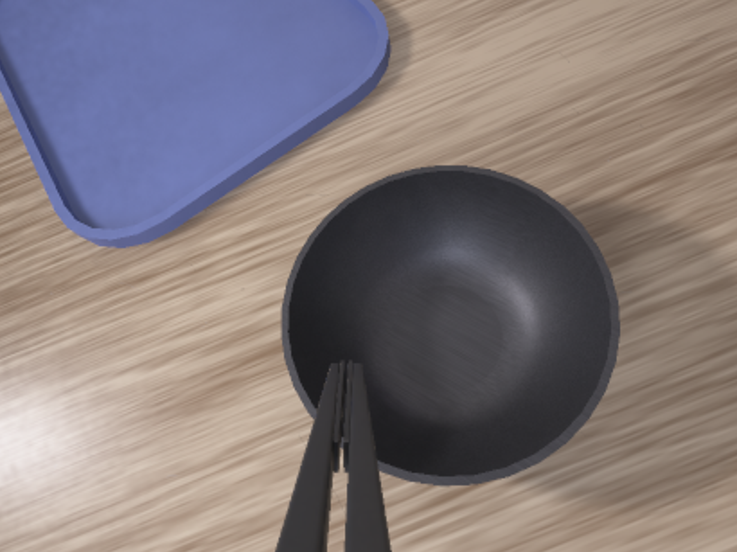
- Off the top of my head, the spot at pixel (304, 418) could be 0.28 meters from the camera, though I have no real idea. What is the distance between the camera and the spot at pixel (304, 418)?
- 0.252 meters
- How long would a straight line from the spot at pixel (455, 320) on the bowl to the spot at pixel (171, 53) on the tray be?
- 0.27 meters
